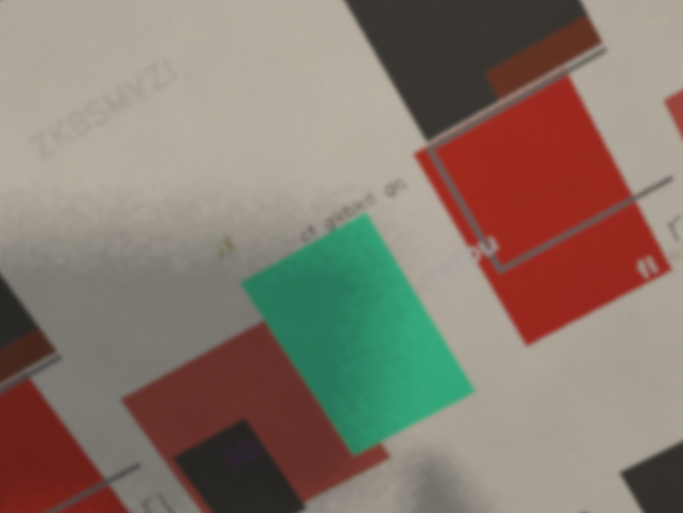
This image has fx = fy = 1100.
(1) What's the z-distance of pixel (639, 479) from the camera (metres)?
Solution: ~0.207 m
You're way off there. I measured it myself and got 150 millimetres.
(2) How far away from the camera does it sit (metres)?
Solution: 0.15 m
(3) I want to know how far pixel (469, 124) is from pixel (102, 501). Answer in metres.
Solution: ~0.067 m
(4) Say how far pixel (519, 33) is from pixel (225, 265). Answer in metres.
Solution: ~0.044 m
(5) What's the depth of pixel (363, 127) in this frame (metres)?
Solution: ~0.128 m
